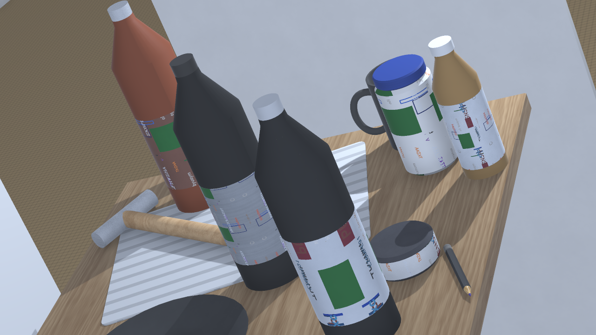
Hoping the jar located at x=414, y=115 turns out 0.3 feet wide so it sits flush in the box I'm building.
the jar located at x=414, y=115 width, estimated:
0.2 feet
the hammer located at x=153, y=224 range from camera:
7.4 feet
